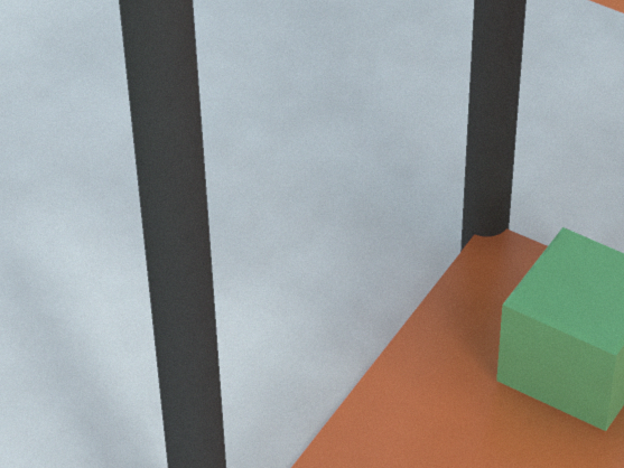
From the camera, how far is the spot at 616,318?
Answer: 583 millimetres.
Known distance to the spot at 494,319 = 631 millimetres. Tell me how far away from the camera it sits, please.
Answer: 631 millimetres.
